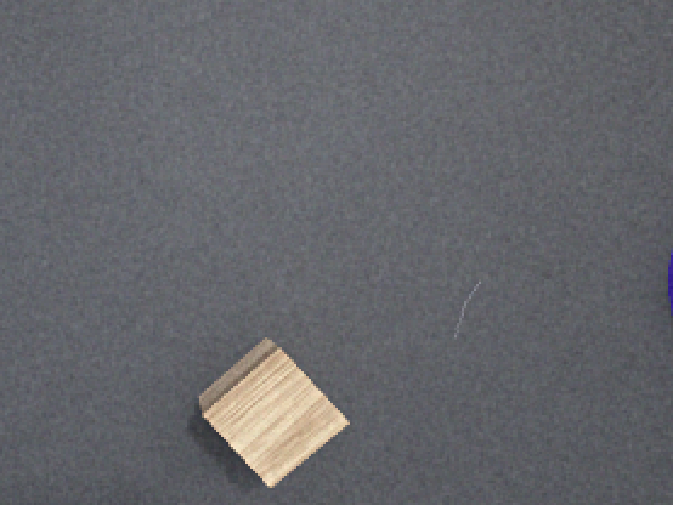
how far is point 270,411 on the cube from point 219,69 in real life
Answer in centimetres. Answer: About 11.5 cm.
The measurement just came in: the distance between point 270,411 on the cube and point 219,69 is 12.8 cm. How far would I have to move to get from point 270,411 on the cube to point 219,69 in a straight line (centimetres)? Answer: 12.8 cm.
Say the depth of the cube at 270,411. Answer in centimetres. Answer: About 24.9 cm.
